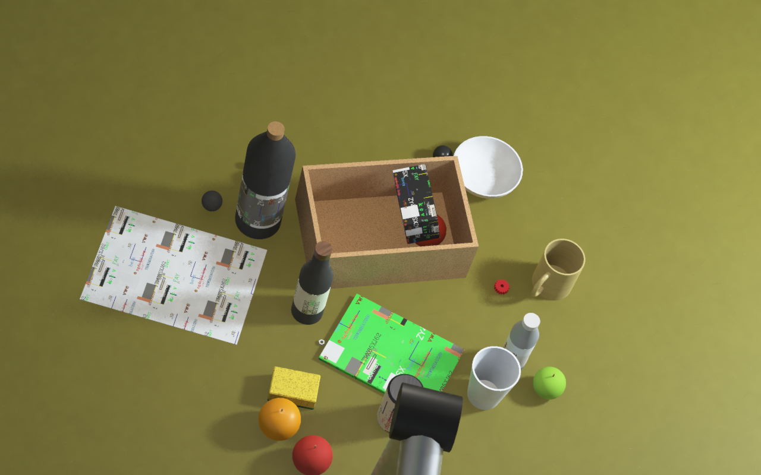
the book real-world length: 0.23 m
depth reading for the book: 3.26 m
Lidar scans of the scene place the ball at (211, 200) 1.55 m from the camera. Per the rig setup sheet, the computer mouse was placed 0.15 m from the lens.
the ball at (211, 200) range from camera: 1.55 m
